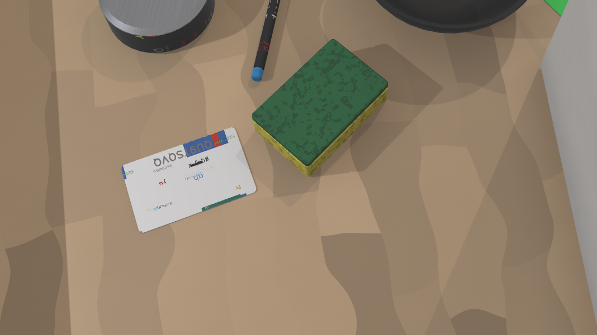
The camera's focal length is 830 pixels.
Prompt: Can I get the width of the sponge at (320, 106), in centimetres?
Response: 6

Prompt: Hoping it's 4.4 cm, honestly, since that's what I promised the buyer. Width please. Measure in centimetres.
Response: 6

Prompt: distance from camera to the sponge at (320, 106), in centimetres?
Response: 58.3

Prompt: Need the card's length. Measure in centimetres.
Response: 8.5

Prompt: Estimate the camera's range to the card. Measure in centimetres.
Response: 58.9

